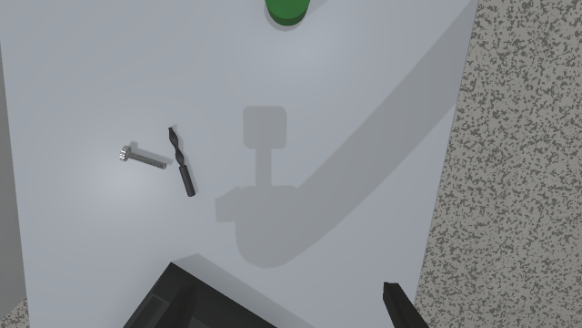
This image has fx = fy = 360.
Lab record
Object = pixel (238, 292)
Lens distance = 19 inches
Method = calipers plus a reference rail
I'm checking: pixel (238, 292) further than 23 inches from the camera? Nope
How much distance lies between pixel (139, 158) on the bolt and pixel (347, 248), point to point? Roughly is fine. Around 11 inches
